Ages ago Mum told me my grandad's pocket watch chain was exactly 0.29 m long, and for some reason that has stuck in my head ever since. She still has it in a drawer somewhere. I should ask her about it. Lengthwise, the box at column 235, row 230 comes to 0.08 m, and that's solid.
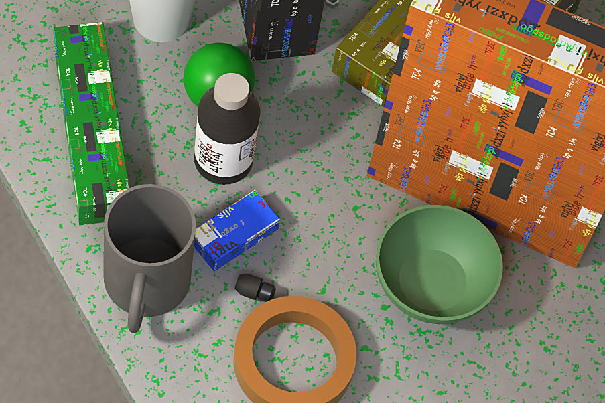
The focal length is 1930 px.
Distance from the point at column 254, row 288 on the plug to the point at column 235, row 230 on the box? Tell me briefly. Straight line: 0.06 m.
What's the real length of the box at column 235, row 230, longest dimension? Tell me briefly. 0.08 m, as you mentioned.
